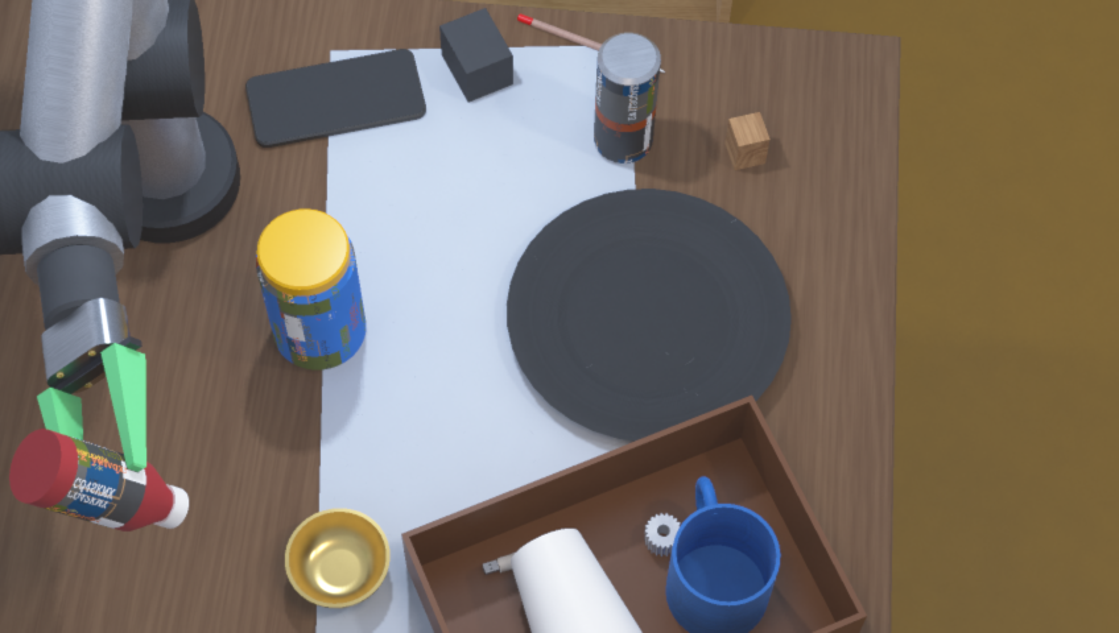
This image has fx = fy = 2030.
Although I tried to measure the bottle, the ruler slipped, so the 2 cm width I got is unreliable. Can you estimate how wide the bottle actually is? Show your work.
Depth ≈ 140.4 cm
Edge pixels: (88, 521), (110, 450)
Size in pixels = sqrt((110 - 88)^2 + (521 - 450)^2) = 74 px
Real size = depth * size in pixels / focal length = 140.4 * 74 / 2030 = 5.1 cm
